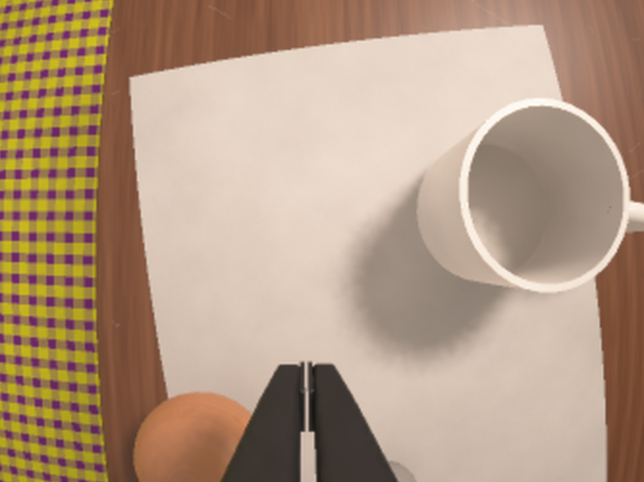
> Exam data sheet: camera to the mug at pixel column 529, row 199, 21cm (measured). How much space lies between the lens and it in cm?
21
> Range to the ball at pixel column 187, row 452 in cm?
16
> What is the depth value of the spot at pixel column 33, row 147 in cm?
92.8
